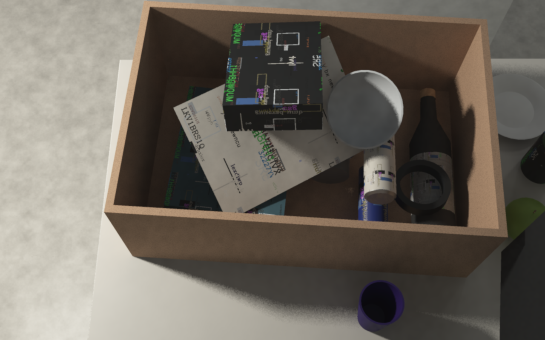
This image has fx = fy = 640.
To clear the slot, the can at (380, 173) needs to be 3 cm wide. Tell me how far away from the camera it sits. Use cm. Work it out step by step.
Physical size ≈ 5.1 cm
Opposite edges: (364, 170), (395, 169)
Size in the image = √((395 - 364)² + (170 - 169)²) = 31 px
Depth = focal length · physical size / size in the image = 640 · 5.1 / 31 = 105.3 cm
